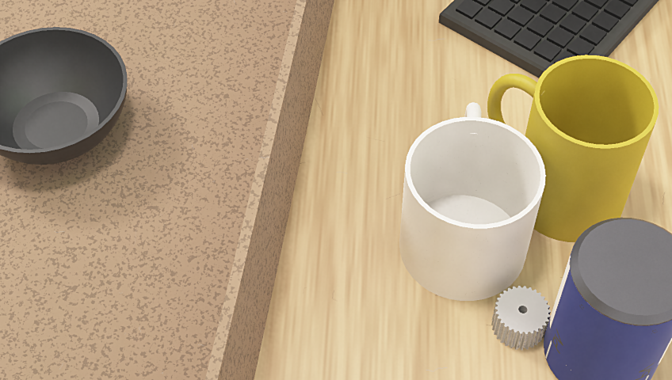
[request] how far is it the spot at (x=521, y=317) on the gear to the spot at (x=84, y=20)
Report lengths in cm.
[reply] 44.4 cm
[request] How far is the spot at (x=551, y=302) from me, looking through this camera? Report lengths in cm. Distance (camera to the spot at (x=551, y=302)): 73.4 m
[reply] It looks closer to 73.4 cm, so I'd double-check that 73.4 m.
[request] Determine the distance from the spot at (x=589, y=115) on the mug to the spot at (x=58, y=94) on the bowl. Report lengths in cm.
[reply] 40.7 cm
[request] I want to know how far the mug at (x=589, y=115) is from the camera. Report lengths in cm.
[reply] 76.6 cm
